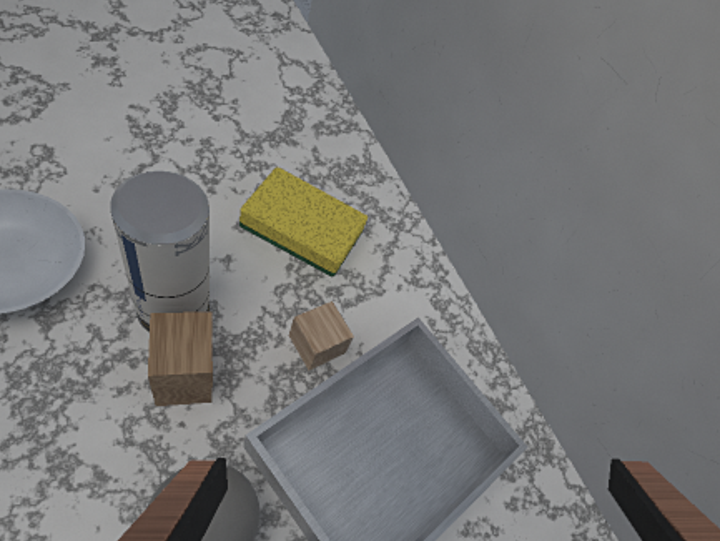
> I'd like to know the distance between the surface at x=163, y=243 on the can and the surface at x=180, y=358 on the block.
about 8.1 cm
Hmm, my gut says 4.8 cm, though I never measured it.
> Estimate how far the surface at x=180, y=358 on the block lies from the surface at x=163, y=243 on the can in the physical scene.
about 8.1 cm
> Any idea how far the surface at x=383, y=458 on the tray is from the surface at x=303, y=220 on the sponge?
about 20.8 cm
